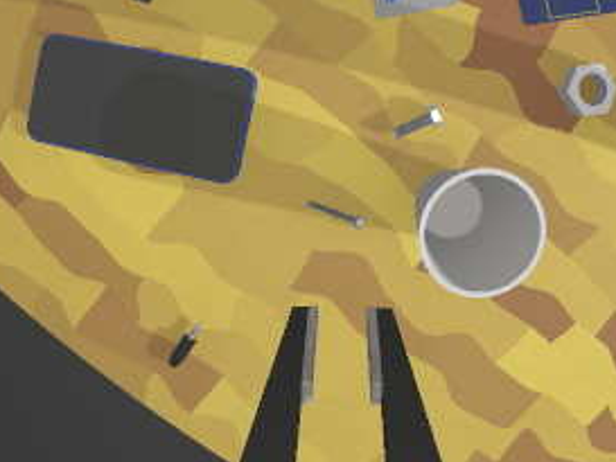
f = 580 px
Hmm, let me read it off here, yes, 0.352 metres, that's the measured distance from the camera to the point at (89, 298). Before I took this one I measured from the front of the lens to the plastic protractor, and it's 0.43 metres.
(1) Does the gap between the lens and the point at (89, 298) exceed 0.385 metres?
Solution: Nope.
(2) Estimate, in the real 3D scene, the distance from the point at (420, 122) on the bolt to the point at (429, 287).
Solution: About 0.098 metres.
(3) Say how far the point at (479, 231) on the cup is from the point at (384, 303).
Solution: About 0.071 metres.
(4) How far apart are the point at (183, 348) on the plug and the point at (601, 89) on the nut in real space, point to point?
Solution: About 0.293 metres.
